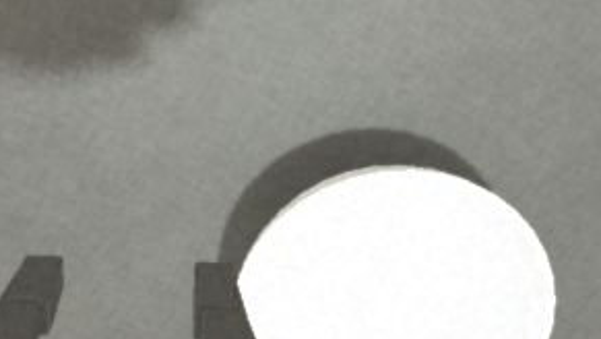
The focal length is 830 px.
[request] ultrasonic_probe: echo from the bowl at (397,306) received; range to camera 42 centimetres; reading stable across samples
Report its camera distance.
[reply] 42 centimetres.
